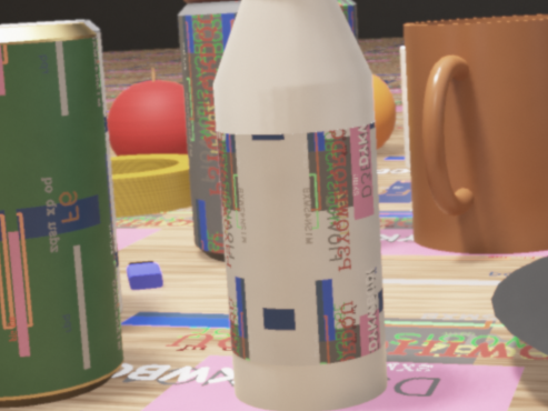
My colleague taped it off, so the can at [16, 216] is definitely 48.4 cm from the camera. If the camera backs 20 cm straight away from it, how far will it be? 68.4 cm.
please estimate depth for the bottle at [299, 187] Approximately 45.9 cm.
